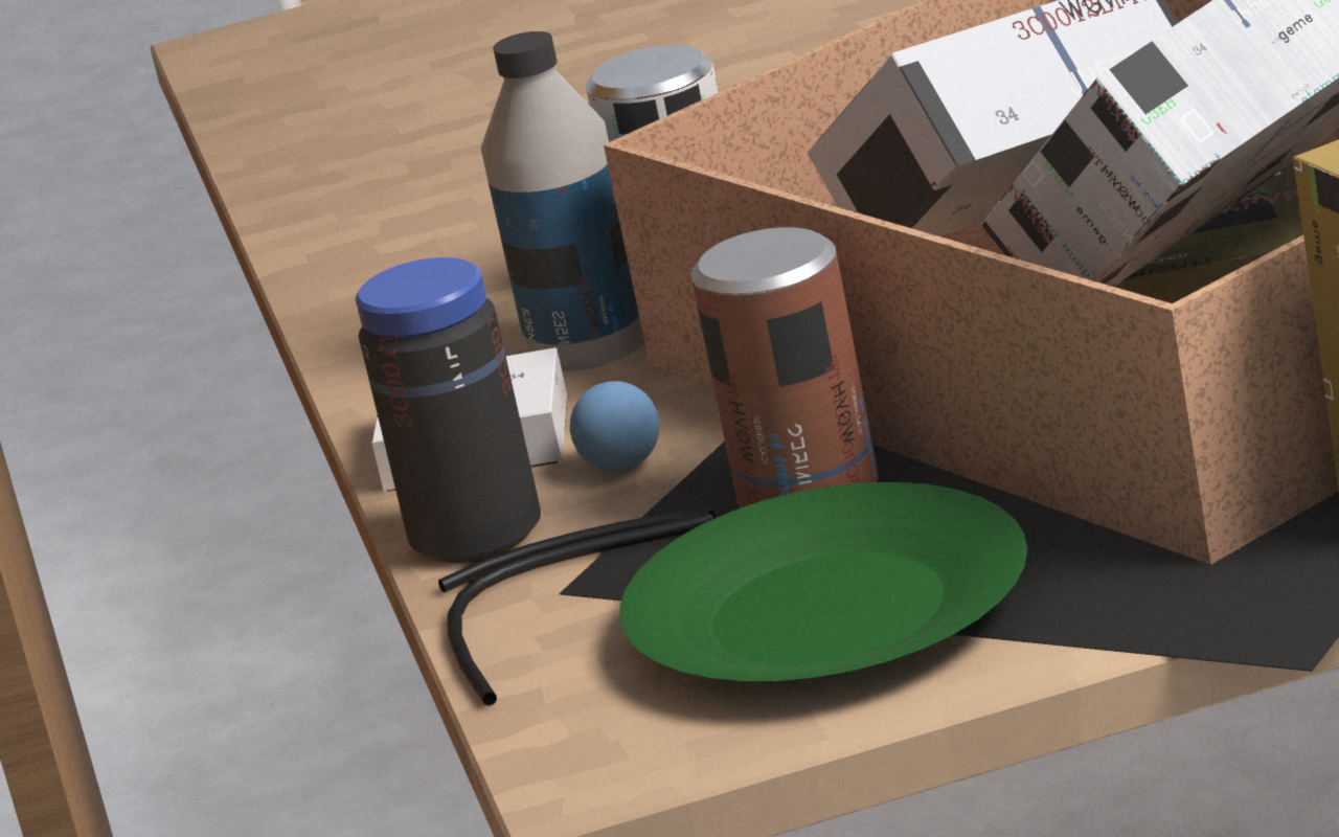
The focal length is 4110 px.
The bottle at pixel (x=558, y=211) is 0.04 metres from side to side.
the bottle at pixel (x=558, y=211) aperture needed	0.04 metres.
